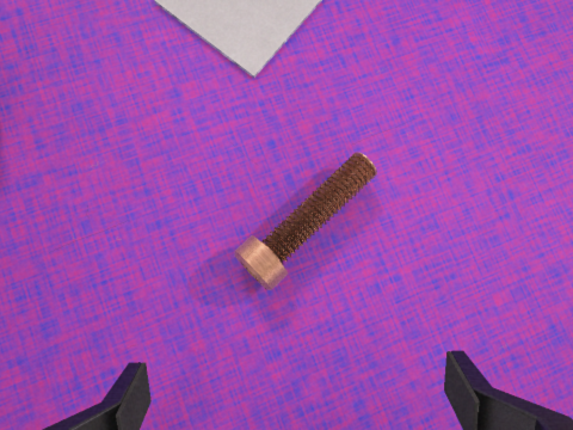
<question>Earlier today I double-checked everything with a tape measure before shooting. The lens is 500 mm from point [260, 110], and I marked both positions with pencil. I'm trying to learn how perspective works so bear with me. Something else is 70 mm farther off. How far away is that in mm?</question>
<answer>570 mm</answer>
